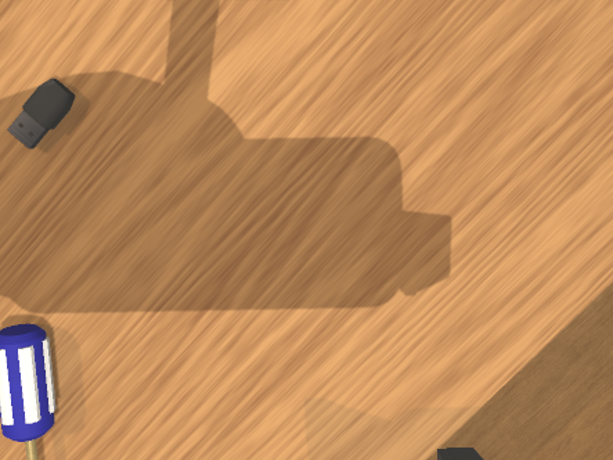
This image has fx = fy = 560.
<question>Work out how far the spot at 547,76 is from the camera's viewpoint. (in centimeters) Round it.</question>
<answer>25 cm.</answer>
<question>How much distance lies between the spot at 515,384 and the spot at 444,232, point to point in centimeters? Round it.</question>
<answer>111 cm.</answer>
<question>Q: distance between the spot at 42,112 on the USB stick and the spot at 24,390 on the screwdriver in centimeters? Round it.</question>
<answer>12 cm.</answer>
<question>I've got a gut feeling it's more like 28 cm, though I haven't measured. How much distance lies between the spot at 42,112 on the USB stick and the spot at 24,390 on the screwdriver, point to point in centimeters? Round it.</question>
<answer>12 cm.</answer>
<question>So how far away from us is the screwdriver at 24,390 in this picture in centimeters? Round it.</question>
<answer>24 cm.</answer>
